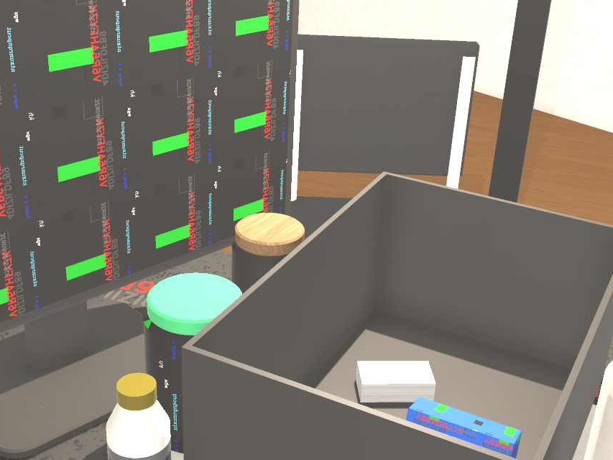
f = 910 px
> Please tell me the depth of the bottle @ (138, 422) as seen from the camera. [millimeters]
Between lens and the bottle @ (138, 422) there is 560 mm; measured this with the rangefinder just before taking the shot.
560 mm, as you mentioned.
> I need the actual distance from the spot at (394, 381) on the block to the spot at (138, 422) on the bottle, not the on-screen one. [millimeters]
234 mm
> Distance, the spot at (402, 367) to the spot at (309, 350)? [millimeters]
78 mm
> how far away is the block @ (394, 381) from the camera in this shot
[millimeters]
The depth is 717 mm.
